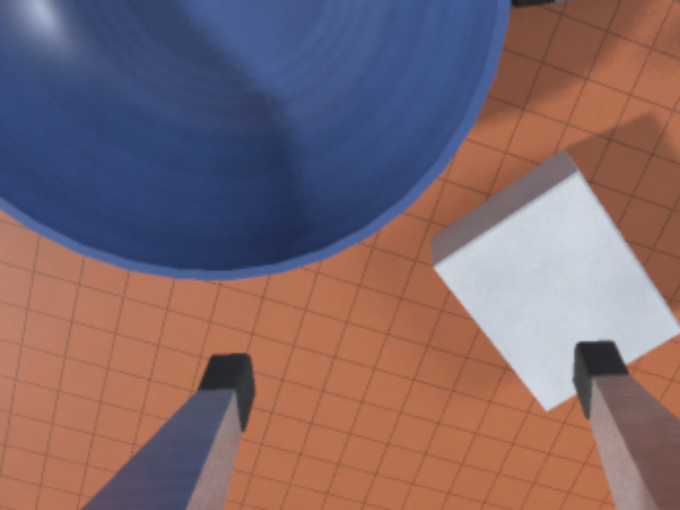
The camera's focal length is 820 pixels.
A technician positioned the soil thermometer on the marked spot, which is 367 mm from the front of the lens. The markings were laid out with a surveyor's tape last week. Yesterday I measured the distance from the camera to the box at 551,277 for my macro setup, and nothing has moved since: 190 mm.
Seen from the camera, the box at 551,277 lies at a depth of 190 mm.
